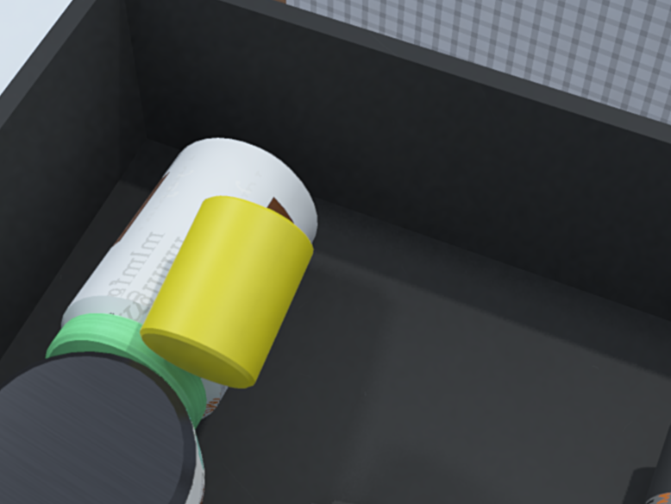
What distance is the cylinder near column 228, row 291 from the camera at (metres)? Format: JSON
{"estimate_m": 0.503}
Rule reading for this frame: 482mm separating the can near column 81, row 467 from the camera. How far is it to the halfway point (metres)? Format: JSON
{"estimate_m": 0.241}
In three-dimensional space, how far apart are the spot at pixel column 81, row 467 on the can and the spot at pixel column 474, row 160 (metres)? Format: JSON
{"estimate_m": 0.229}
